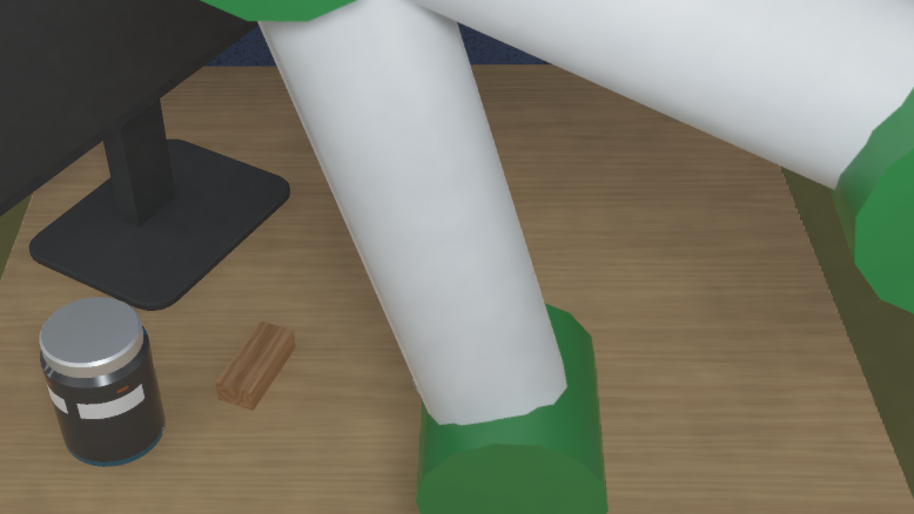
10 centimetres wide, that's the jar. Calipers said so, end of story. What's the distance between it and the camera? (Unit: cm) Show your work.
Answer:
Real span ≈ 10.0 cm (as stated)
Edge pixels: (50, 397), (154, 366)
Span in pixels = √((154 − 50)² + (397 − 366)²) = 109 px
Focal length ≈ 1160 px
Depth = focal length × real span ÷ span in pixels = 1160 × 10.0 ÷ 109 = 106.4 cm
